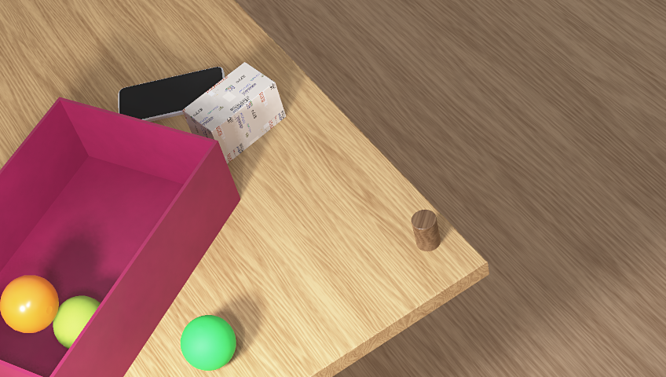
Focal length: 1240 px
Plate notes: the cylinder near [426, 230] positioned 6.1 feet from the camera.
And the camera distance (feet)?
6.1
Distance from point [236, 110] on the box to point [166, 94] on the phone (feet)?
0.7
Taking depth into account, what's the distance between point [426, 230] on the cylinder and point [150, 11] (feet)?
2.7
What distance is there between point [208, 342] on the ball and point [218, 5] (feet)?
2.7
